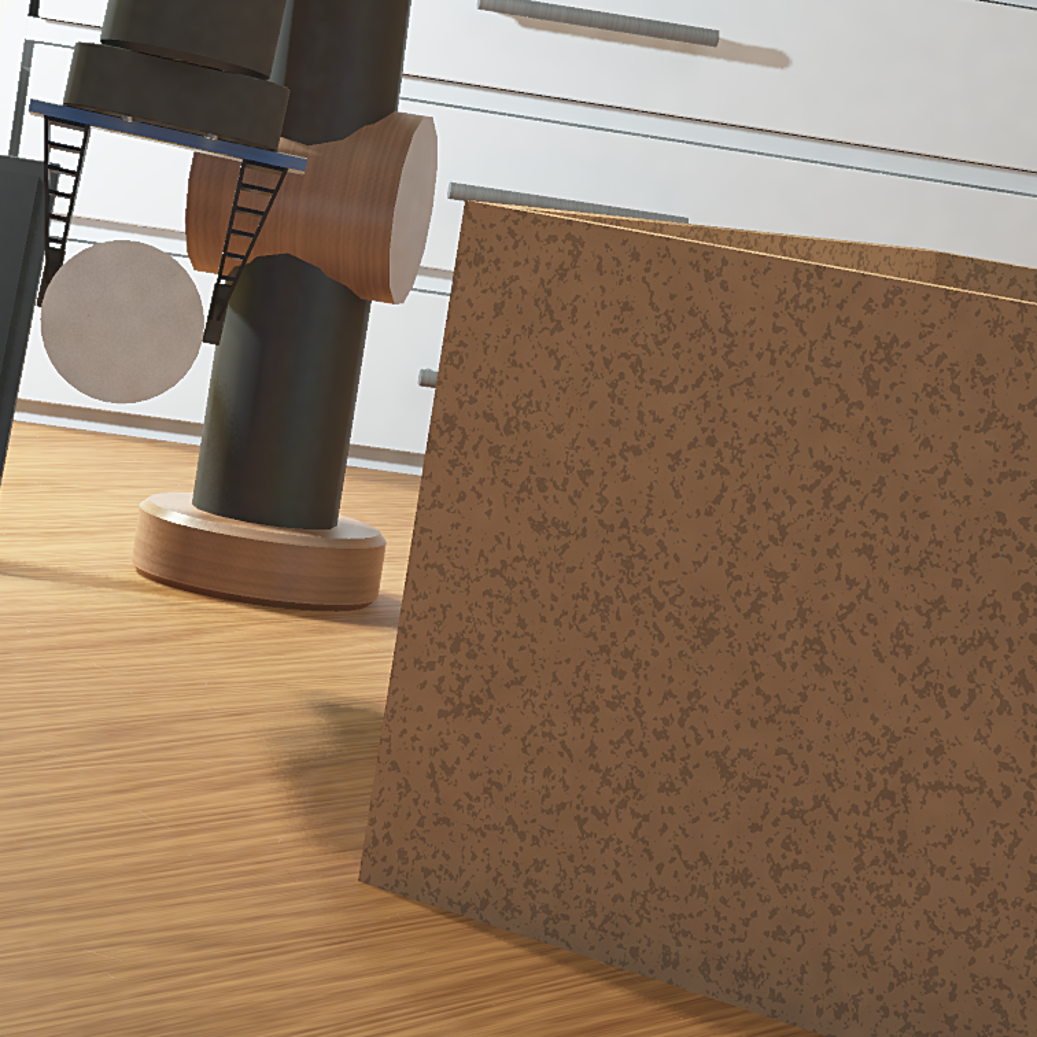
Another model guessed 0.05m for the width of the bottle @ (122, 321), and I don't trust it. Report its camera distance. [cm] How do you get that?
True span ≈ 5.9 cm
Opposite edges: (50, 285), (195, 358)
Apparent span = √((195 − 50)² + (358 − 285)²) = 162 px
Focal length ≈ 3560 px
Distance = focal length × true span ÷ apparent span = 3560 × 5.9 ÷ 162 = 129.7 cm
